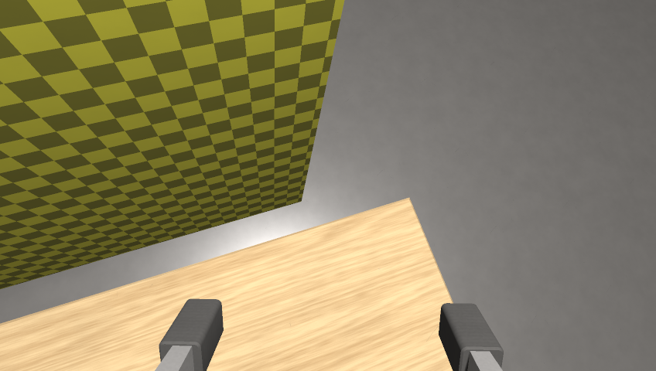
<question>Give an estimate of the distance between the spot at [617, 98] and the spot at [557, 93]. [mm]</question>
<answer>227 millimetres</answer>
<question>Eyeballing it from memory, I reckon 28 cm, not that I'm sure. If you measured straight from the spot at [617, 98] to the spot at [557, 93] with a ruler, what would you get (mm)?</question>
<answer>227 millimetres</answer>
